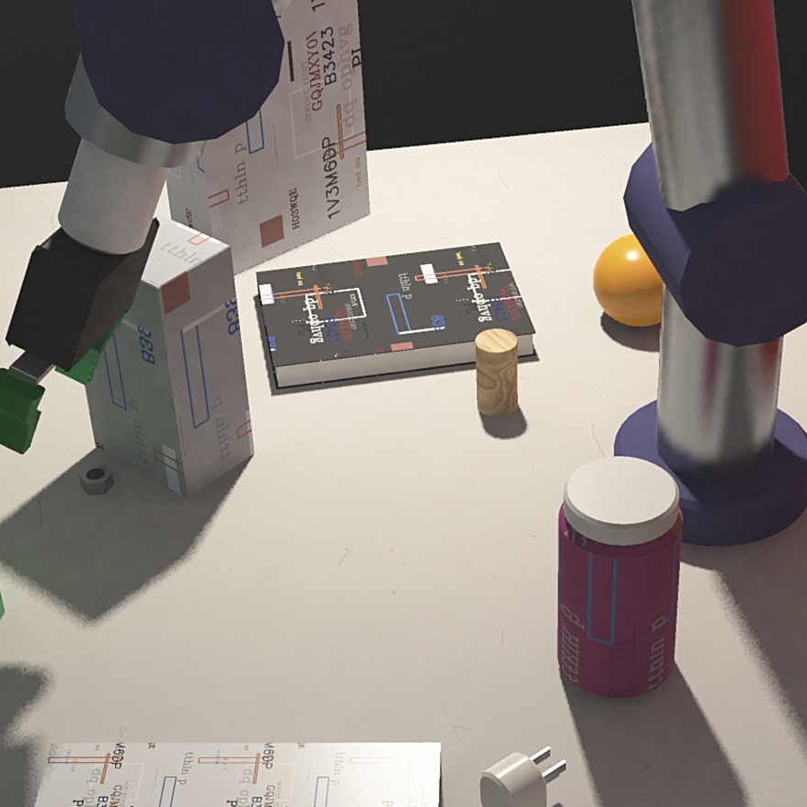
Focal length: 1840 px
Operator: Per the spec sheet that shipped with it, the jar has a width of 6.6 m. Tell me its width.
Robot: It looks closer to 6.6 cm, so I'd double-check that 6.6 m.
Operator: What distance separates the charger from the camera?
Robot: Approximately 95.8 cm.
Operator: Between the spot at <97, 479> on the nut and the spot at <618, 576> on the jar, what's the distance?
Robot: Roughly 39.7 cm in a straight line.
